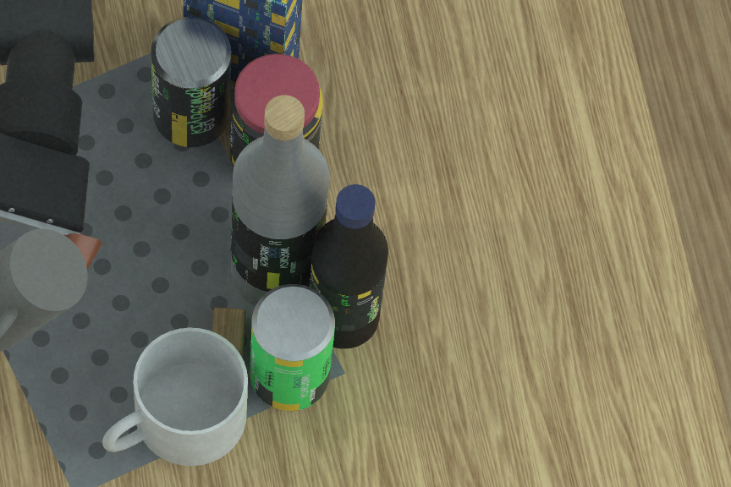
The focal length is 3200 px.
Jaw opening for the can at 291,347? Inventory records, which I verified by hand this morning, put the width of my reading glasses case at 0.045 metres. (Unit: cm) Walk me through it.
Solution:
Depth ~ 253.6 cm
Opposite edges: (250, 345), (332, 349)
Size in pixels = sqrt((332 - 250)**2 + (349 - 345)**2) = 82 px
True size = depth * size in pixels / focal length = 253.6 * 82 / 3200 = 6.5 cm
